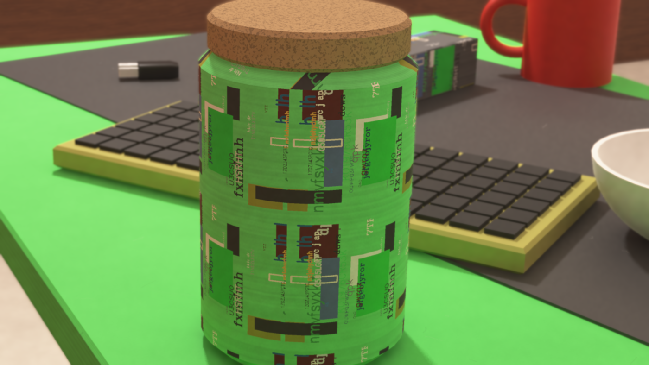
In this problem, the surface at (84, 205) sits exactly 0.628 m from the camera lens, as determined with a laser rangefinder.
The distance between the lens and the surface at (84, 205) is 0.628 m.
